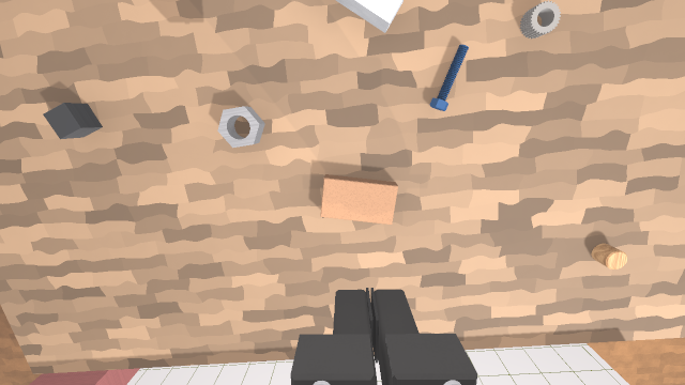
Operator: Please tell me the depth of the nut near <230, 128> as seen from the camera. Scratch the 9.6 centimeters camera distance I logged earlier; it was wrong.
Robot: It's about 29.7 centimeters away.
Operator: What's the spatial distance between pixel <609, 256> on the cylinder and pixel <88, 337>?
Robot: Just about 66.3 centimeters.
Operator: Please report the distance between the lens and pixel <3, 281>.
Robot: That's 36.6 centimeters.
